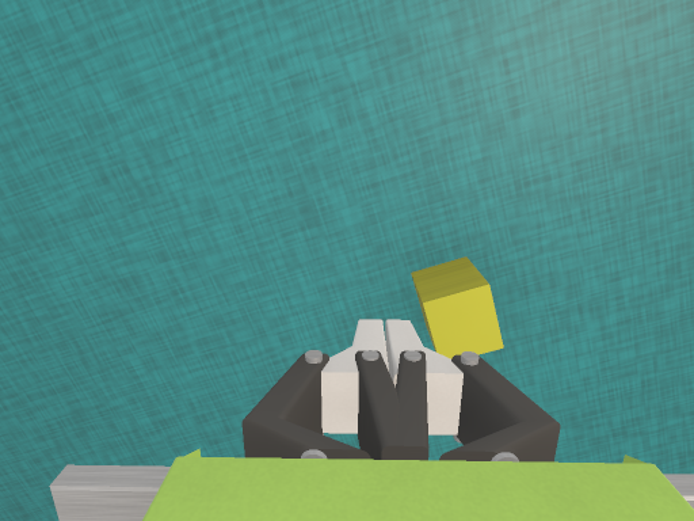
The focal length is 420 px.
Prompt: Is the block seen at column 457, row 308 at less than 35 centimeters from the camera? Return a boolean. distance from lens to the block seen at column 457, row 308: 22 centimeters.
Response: True.

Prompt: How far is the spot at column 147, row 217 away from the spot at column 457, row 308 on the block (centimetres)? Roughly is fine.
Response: Approximately 19 centimeters.

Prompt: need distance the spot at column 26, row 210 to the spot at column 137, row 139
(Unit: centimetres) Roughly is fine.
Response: Approximately 8 centimeters.

